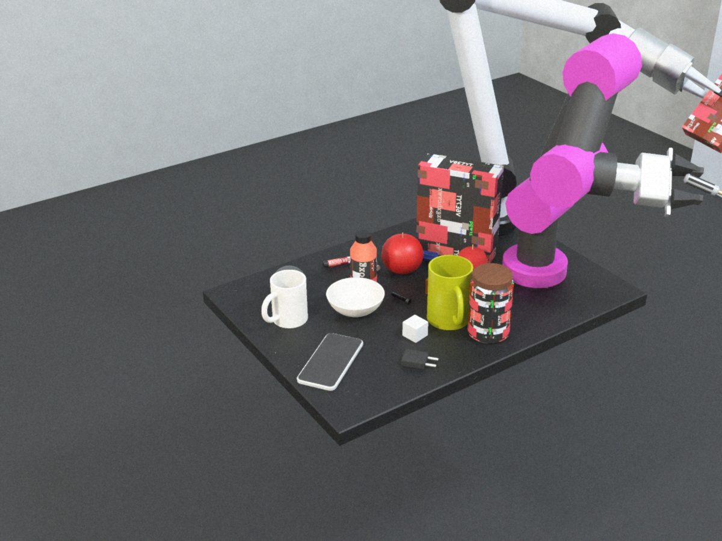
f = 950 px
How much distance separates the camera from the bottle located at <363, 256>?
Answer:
1.82 meters
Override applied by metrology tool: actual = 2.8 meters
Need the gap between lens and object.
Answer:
2.8 meters
